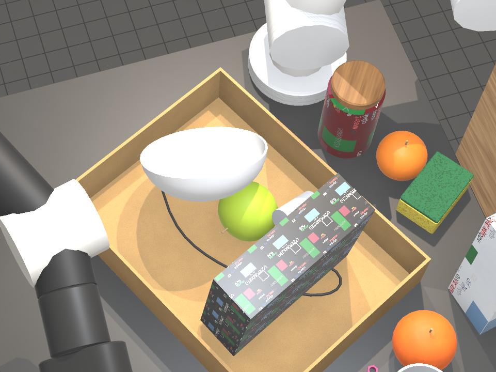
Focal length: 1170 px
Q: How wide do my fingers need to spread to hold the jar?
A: That'd be about 0.08m.
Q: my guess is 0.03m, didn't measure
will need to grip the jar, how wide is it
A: Looks like 0.08m.
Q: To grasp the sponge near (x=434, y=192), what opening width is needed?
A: Around 0.06m, I'd say.
